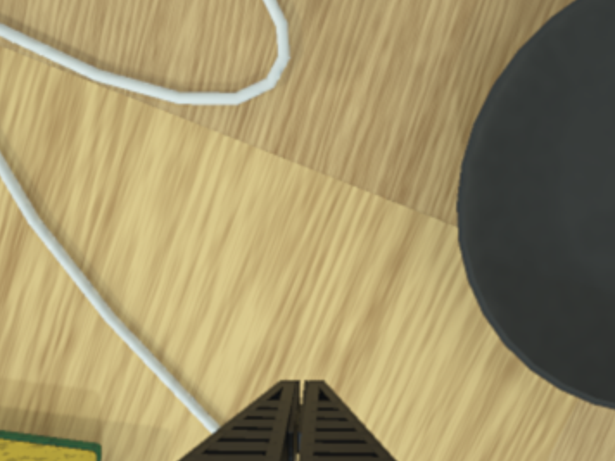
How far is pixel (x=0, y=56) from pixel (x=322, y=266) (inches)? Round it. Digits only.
7

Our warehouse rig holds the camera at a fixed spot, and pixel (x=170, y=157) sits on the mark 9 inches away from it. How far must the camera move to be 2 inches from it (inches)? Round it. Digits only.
7

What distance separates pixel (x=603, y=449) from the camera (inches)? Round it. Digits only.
10

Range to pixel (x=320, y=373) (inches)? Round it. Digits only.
10

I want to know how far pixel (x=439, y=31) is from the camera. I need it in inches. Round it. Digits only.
8

